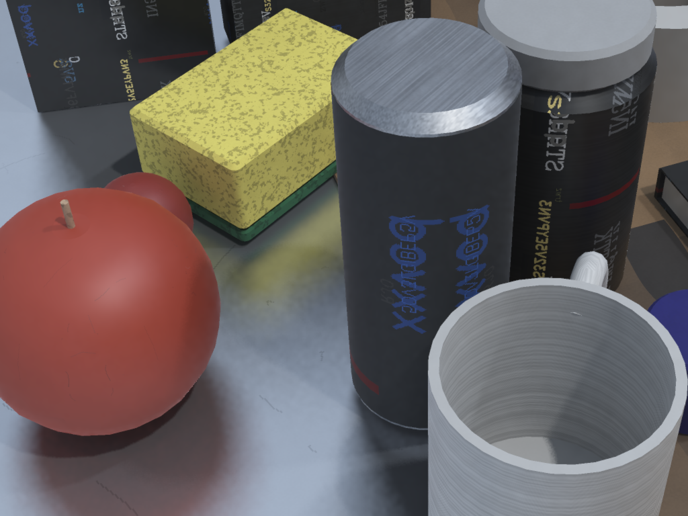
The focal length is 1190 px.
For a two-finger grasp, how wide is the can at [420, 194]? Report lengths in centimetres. 5.1
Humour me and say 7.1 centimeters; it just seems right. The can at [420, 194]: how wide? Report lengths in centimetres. 5.1
